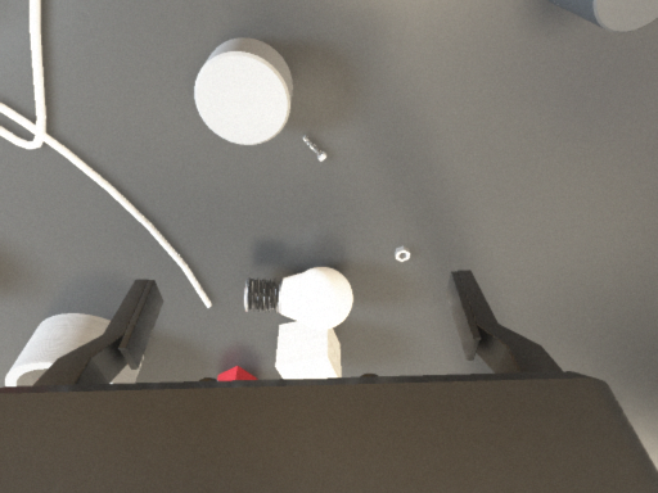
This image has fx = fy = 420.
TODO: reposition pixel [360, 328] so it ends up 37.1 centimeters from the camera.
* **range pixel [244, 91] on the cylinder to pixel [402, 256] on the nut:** 16.5 centimeters
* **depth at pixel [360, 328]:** 36.6 centimeters
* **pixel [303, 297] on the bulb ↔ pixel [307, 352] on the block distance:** 6.6 centimeters
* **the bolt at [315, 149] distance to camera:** 24.8 centimeters
